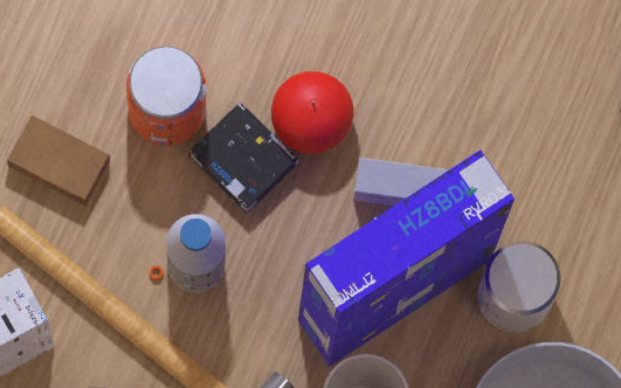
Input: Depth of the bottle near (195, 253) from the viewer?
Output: Roughly 3.78 m from the viewpoint.
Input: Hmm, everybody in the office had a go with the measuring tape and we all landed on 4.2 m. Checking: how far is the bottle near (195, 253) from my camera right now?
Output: No need to estimate: it's 4.2 m.
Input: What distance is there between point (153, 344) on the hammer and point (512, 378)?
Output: It comes to 0.4 m.
